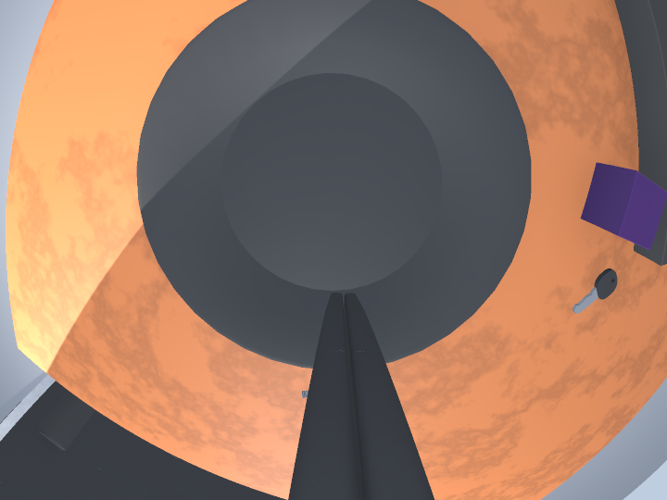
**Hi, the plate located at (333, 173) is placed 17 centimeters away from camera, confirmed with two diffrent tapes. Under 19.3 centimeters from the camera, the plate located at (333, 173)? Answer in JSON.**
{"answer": true}

